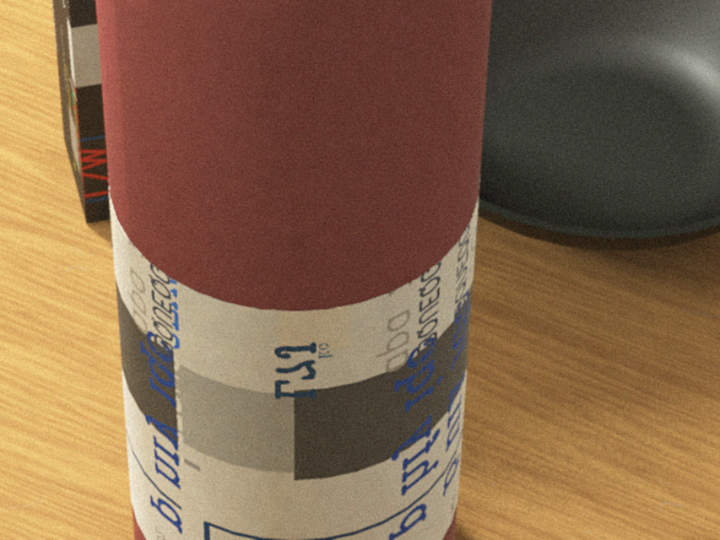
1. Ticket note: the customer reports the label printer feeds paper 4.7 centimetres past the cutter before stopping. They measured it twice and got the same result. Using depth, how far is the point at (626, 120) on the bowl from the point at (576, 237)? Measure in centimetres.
about 9.1 centimetres
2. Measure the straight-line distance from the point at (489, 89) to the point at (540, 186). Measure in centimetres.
about 4.6 centimetres
